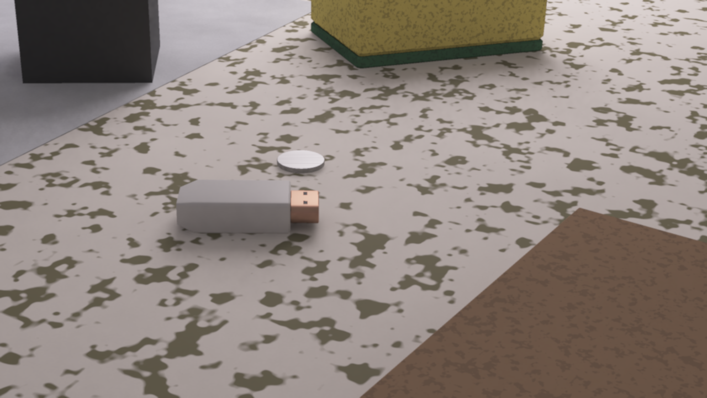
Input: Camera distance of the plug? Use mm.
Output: The plug sits 366 mm from the camera.
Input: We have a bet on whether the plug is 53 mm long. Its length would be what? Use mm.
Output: Along its longest axis, the plug measures 48 mm.
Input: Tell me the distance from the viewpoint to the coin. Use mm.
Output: The range from the camera to the coin is 424 mm.
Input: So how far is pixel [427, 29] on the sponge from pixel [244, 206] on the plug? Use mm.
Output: Between pixel [427, 29] on the sponge and pixel [244, 206] on the plug, the distance is 210 mm.
